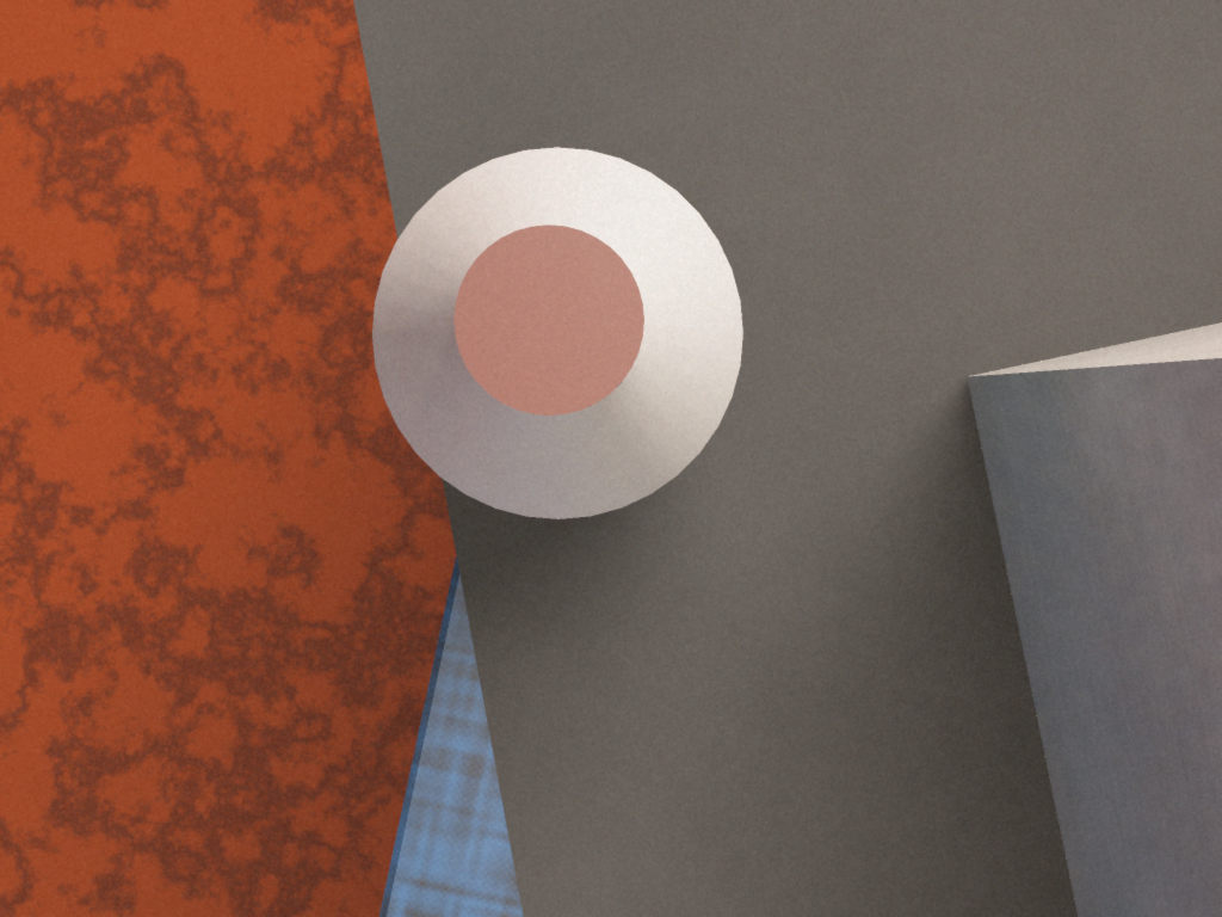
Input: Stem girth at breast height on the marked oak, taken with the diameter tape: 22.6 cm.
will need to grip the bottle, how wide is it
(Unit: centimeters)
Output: about 6.9 cm
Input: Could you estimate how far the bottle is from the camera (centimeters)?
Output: about 29.3 cm
